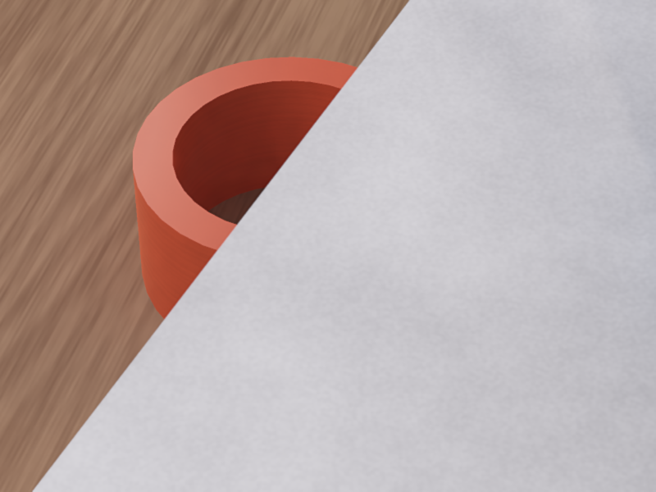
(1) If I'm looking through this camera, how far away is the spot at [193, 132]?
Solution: 66.3cm
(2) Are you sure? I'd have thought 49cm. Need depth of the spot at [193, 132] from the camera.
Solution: 66.3cm
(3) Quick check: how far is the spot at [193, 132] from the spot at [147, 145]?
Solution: 2.3cm
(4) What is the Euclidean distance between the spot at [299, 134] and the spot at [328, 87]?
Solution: 2.5cm
